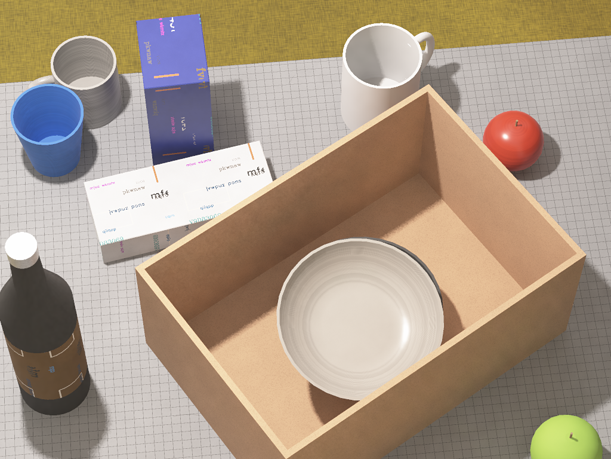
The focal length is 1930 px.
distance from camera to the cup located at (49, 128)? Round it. 2.2 meters.
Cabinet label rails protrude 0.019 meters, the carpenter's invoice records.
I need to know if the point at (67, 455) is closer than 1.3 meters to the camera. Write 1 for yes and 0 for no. 0
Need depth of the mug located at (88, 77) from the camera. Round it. 2.3 meters.
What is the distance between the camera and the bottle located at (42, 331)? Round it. 1.9 meters.
